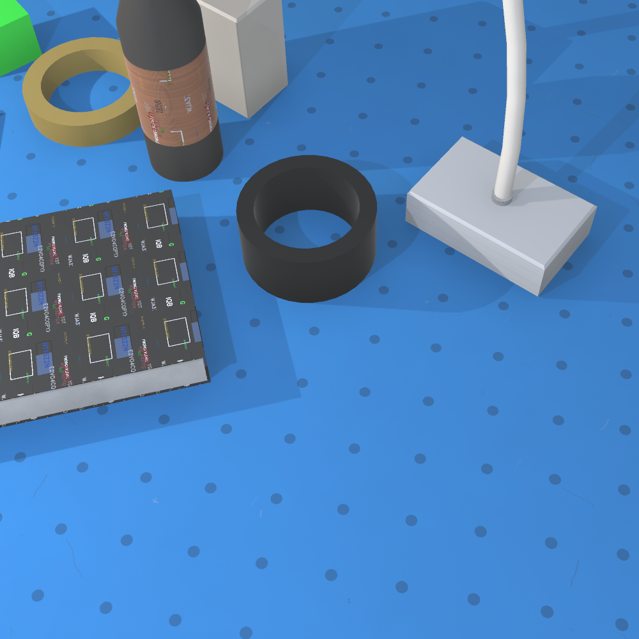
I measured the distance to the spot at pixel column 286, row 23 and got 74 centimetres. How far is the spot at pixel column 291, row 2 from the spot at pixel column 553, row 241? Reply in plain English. The segment joining the spot at pixel column 291, row 2 and the spot at pixel column 553, row 241 has a length of 31 centimetres.
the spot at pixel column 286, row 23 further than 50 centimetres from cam yes
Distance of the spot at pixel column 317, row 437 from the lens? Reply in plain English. The spot at pixel column 317, row 437 sits 55 centimetres from the camera.
